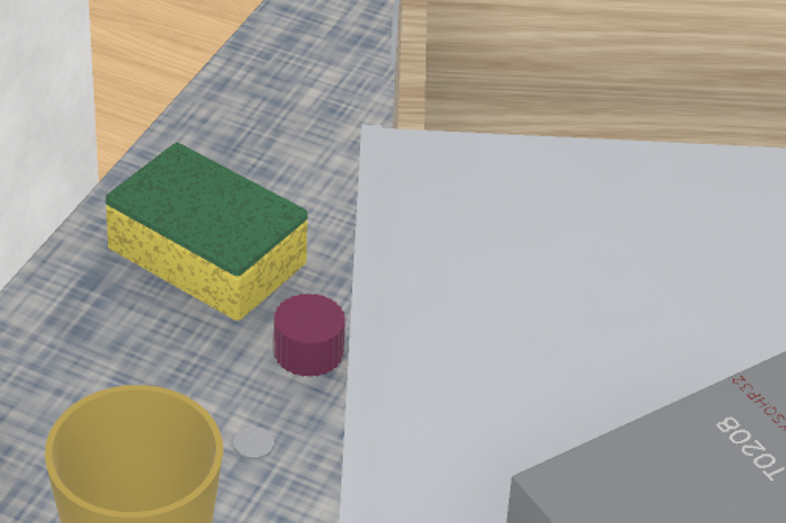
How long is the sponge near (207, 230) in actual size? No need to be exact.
Around 0.1 meters
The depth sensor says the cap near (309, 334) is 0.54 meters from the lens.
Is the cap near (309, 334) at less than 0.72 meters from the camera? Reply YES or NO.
YES
